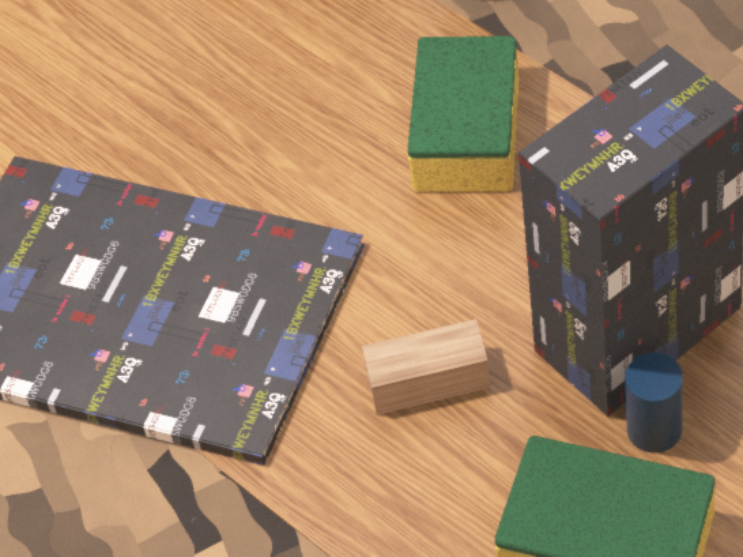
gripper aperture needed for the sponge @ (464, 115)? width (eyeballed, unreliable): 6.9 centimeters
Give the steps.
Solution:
Depth ≈ 126.8 cm
Opposite edges: (411, 114), (516, 114)
Span in pixels = 516 - 411 = 105 px
Focal length ≈ 2170 px
Physical span = depth × span in pixels / focal length = 126.8 × 105 / 2170 = 6.1 cm
